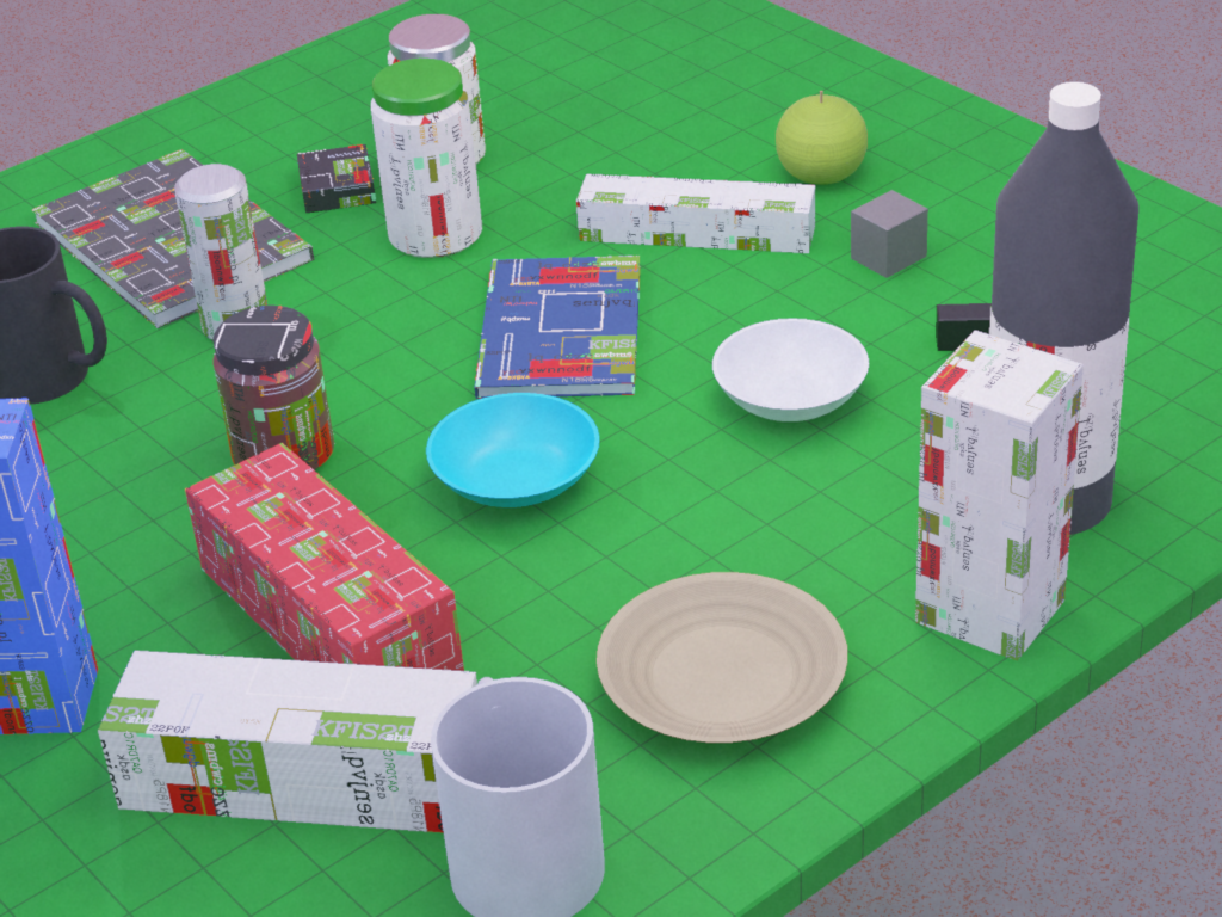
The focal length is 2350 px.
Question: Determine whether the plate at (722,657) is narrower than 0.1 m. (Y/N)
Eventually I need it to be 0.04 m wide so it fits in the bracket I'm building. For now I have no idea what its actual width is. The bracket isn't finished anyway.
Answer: N

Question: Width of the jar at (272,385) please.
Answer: 0.07 m

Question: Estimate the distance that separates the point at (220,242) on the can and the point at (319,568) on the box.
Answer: 0.37 m

